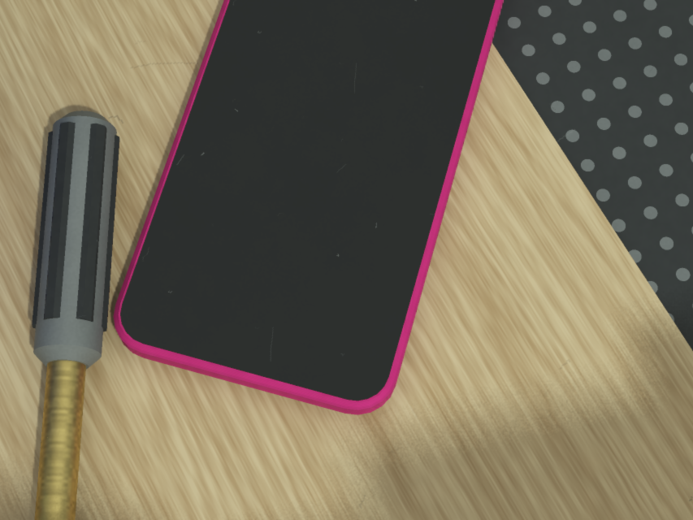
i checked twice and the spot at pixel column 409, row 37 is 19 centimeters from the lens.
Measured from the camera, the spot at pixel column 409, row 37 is 19 centimeters away.
